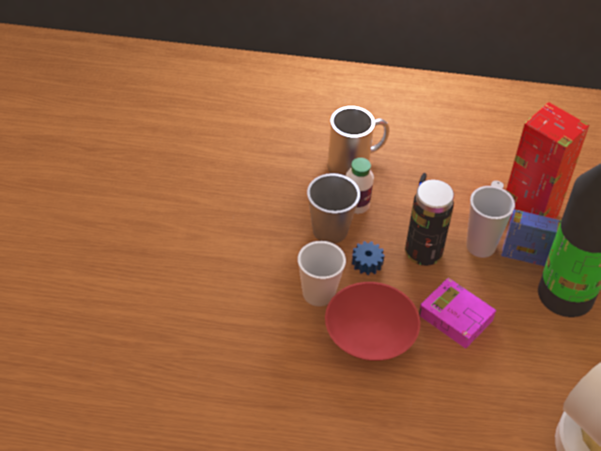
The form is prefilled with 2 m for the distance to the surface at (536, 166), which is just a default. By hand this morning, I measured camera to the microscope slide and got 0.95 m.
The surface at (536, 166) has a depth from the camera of 1.6 m.
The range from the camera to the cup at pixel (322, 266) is 1.59 m.
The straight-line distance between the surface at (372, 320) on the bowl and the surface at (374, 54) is 0.68 m.
